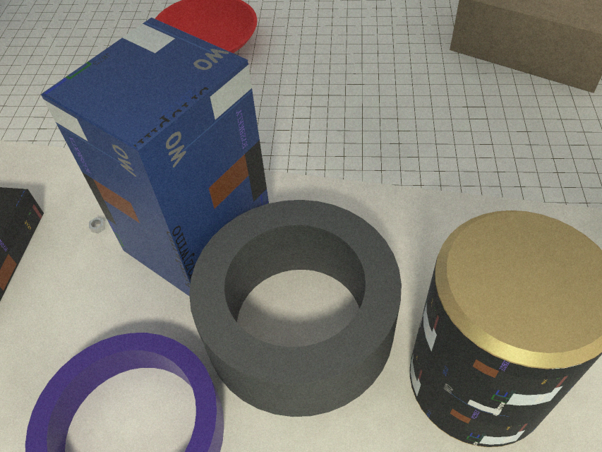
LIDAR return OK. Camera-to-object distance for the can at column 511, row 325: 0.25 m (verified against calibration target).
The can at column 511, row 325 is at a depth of 0.25 m.
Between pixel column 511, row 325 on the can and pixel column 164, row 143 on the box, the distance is 0.193 m.
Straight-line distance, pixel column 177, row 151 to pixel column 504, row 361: 0.196 m.
